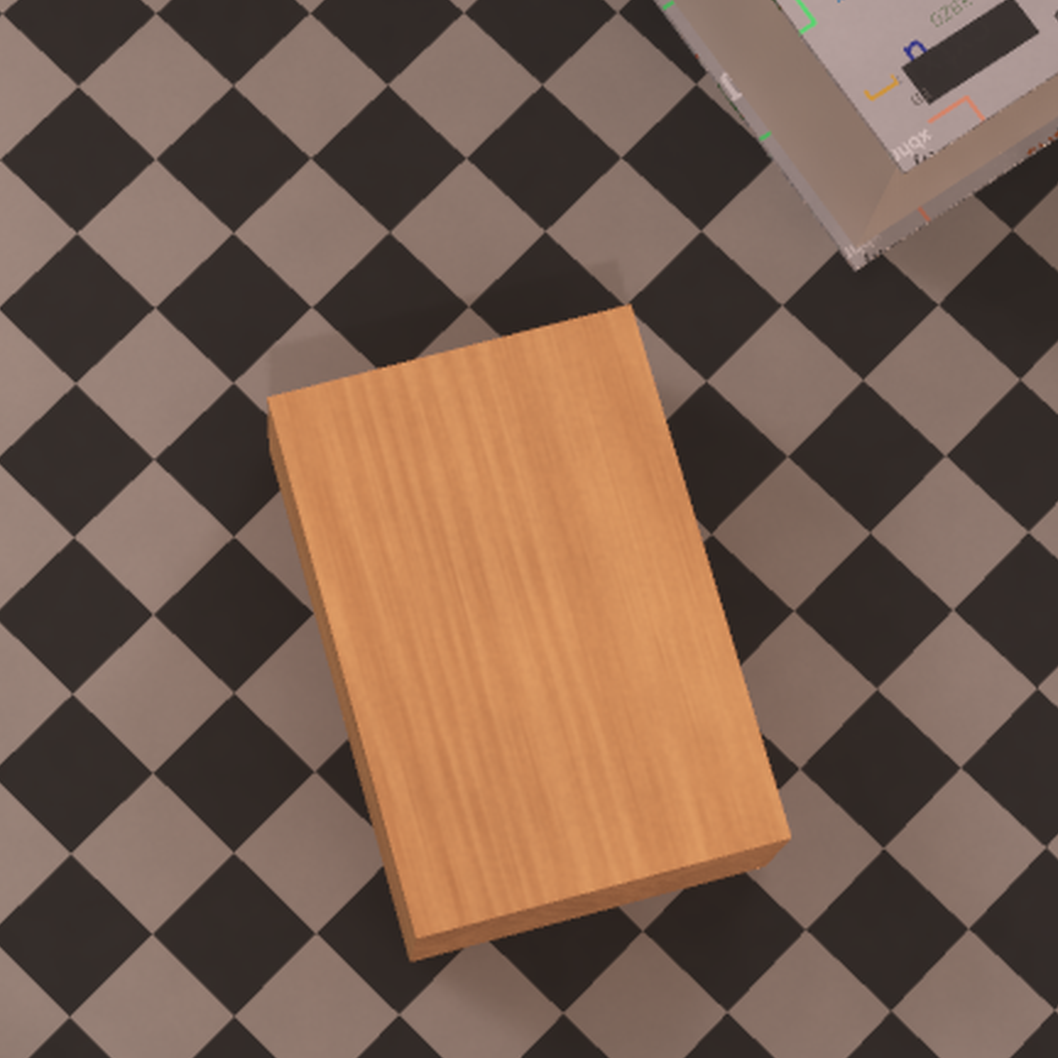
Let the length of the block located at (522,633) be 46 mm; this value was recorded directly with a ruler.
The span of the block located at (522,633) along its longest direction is 46 mm.
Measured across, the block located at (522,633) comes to 31 mm.
